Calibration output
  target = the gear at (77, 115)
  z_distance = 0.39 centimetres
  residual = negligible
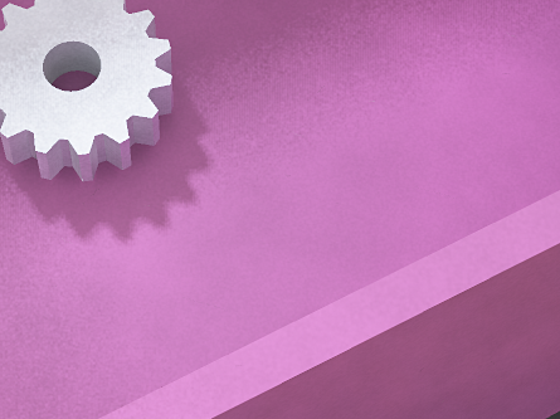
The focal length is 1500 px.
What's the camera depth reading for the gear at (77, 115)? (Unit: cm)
It looks closer to 34.2 centimetres, so I'd double-check that 0.39 centimetres.
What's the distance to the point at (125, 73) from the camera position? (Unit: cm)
Roughly 34.7 centimetres.
